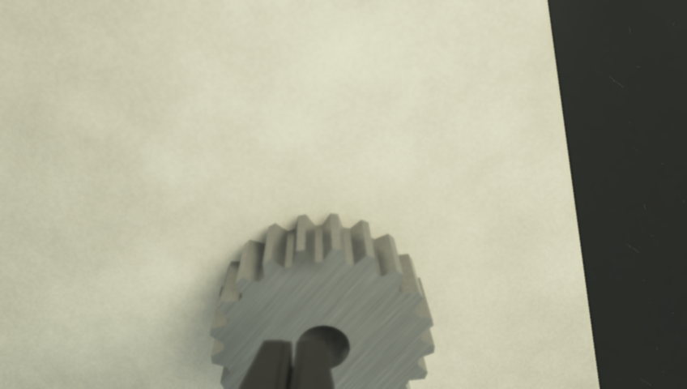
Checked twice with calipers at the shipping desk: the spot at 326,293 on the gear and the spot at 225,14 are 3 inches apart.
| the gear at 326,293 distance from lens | 7 inches. |
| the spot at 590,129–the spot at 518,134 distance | 32 inches. |
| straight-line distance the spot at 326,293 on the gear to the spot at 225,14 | 3 inches. |
